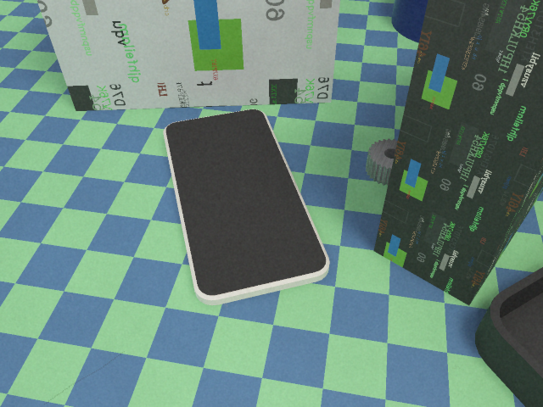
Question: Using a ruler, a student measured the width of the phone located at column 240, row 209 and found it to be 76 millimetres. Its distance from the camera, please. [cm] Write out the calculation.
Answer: Real size: about 7.6 cm (from the question)
Endpoints: (179, 216), (299, 192)
Size in the image = sqrt((299 - 179)^2 + (216 - 192)^2) = 122 px
Focal length: about 510 px
Depth = focal length * real size / size in the image = 510 * 7.6 / 122 = 31.8 cm
